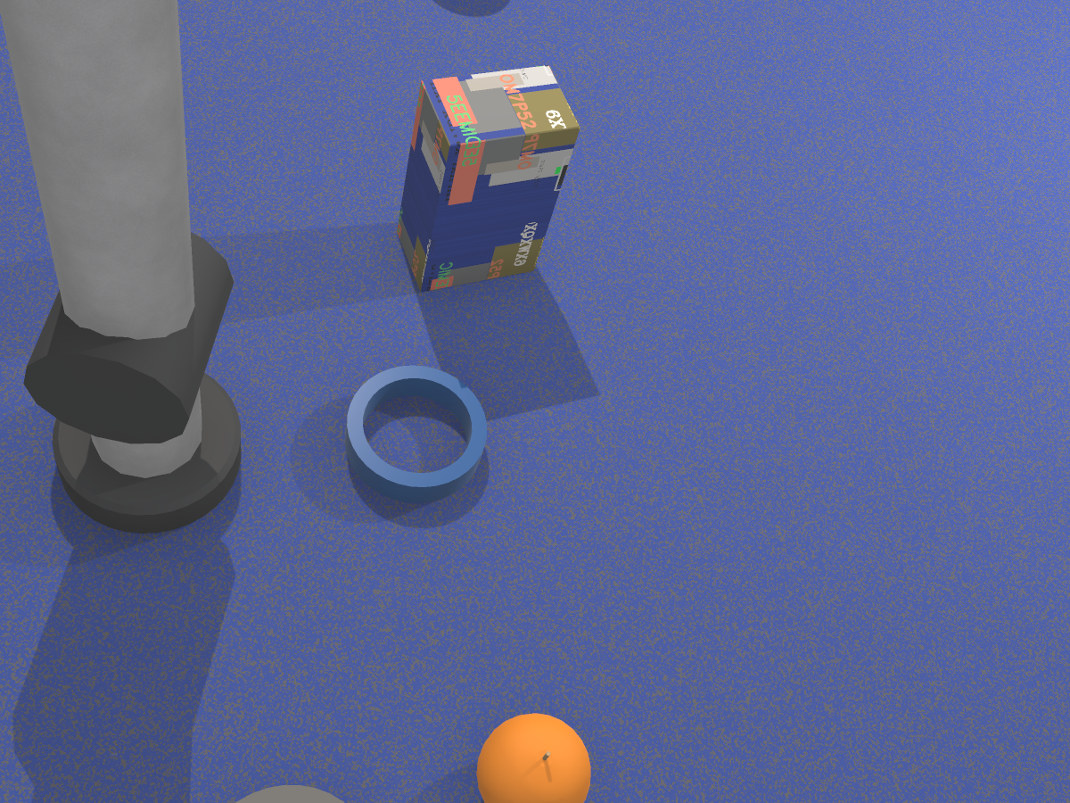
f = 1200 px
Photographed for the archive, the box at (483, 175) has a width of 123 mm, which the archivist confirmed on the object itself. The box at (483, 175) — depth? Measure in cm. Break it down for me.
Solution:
Real span ≈ 12.3 cm (as stated)
Endpoints: (408, 166), (559, 190)
Apparent span = √((559 - 408)² + (190 - 166)²) = 153 px
Distance = focal length · real span / apparent span = 1200 · 12.3 / 153 = 96.5 cm
